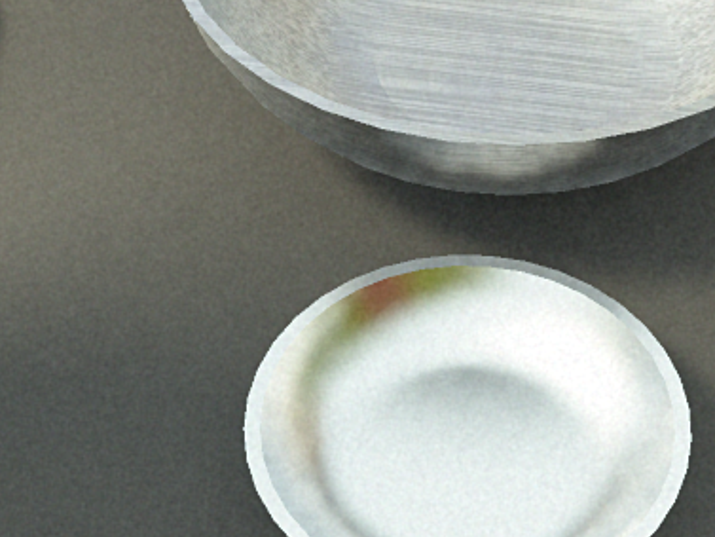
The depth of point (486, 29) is 444 mm.
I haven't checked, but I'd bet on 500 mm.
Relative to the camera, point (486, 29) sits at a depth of 444 mm.
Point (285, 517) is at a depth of 334 mm.
